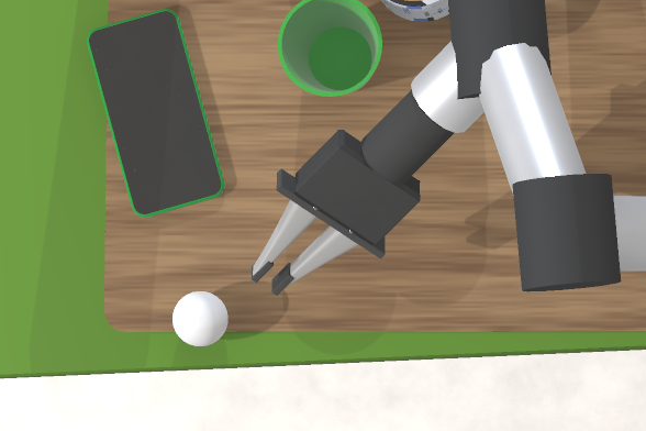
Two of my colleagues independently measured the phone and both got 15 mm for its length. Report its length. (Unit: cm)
It looks closer to 15 cm, so I'd double-check that 15 mm.
